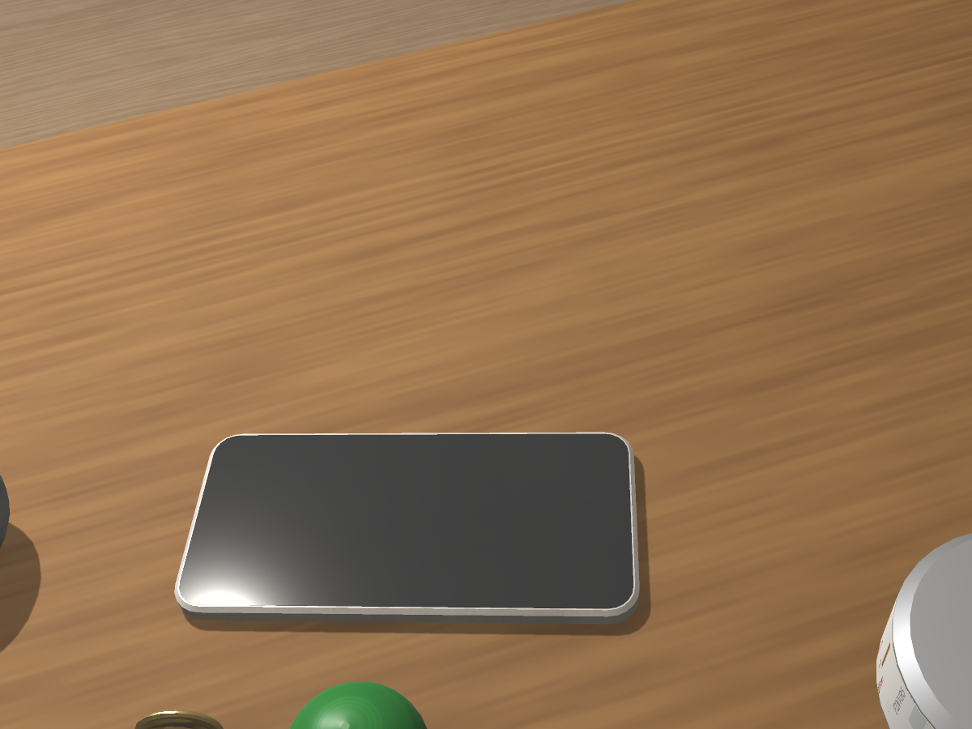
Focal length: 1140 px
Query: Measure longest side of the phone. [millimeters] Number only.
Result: 156
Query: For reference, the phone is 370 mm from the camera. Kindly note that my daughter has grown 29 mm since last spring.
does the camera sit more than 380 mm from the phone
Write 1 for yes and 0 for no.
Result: 0
